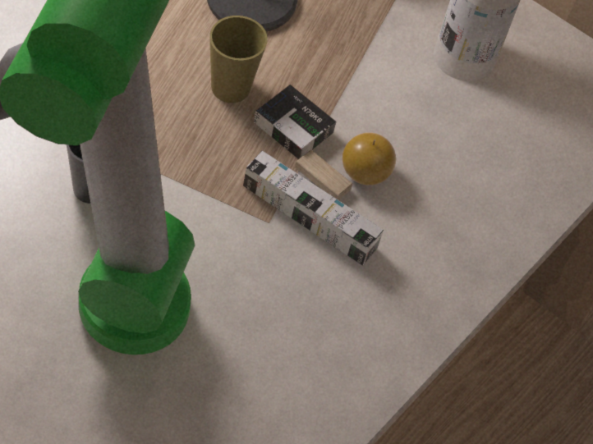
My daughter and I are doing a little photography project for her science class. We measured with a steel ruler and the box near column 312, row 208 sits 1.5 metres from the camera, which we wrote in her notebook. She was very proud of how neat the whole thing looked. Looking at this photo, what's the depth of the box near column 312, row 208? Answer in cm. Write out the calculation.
Distance = 150.0 cm (your figure)
There's nothing to calculate: the depth is 150.0 cm.
